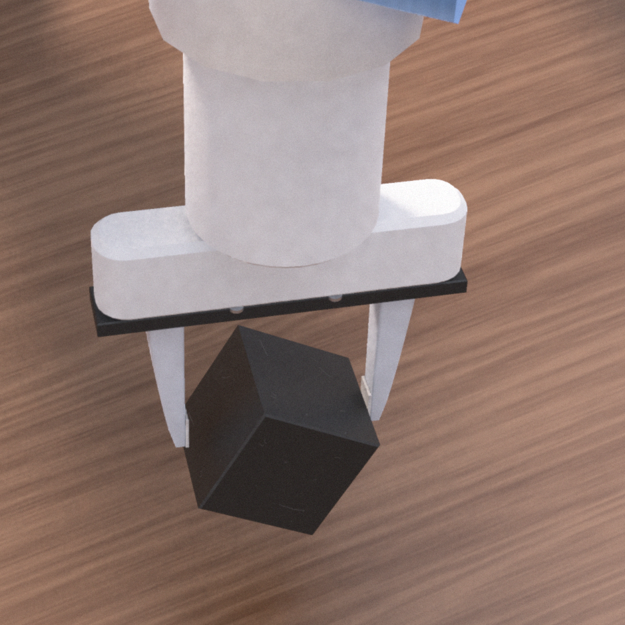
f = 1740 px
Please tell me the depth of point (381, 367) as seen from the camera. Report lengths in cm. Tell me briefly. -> In camera coordinates, point (381, 367) has a depth of 62.3cm.
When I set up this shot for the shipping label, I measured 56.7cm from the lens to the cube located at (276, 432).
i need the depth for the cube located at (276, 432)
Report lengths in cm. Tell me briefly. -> The depth of the cube located at (276, 432) is 56.7cm.
